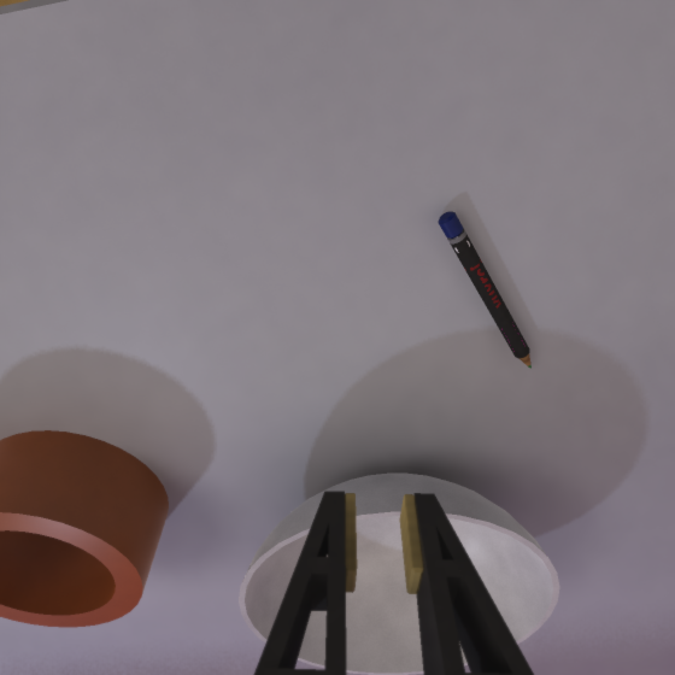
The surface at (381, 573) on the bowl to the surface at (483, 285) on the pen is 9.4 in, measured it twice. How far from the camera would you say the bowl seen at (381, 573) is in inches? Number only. 14.4
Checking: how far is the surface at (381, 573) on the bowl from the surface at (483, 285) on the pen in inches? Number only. 9.4
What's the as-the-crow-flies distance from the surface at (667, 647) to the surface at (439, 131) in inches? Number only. 19.9
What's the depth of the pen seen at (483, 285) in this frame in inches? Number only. 9
